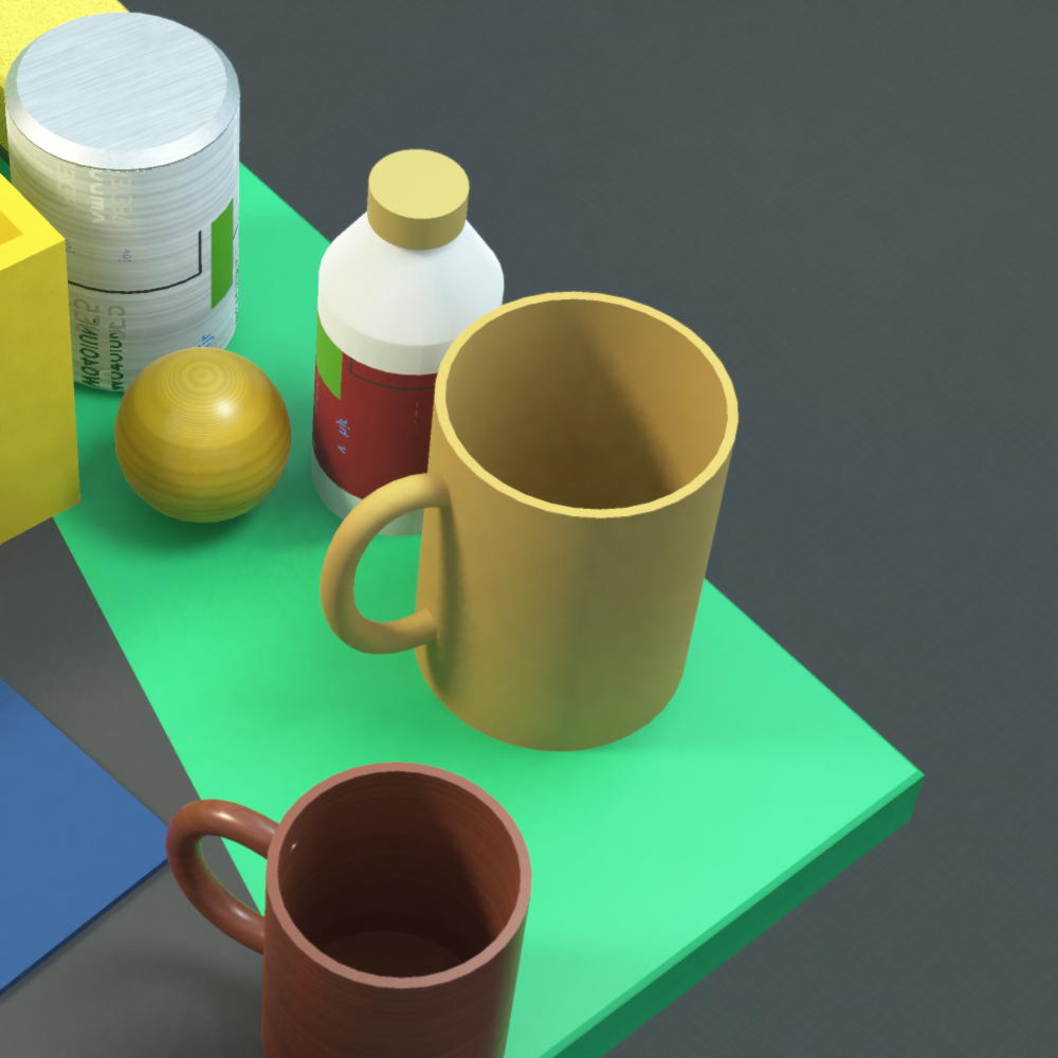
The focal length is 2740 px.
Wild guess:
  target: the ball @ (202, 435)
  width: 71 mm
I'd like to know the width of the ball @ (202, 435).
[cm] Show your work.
Distance: about 87.1 cm
Edge pixels: (114, 434), (290, 434)
Size in pixels = 290 - 114 = 176 px
True size = distance * size in pixels / focal length = 87.1 * 176 / 2740 = 5.6 cm
